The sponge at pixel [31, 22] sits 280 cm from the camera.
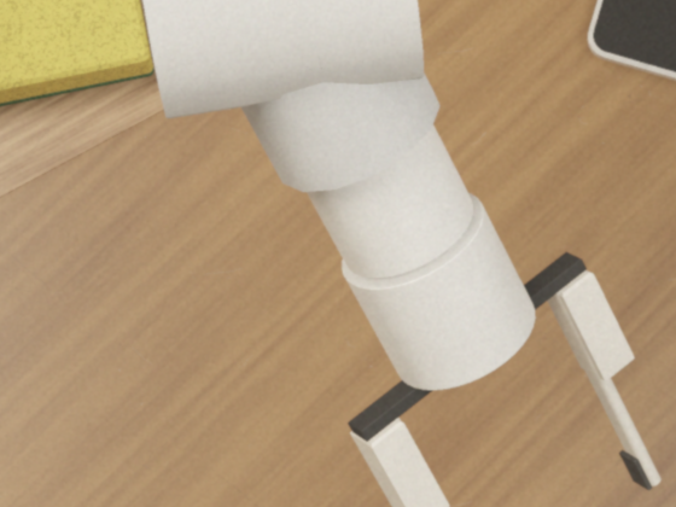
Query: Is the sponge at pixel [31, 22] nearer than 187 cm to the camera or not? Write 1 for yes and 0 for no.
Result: 0
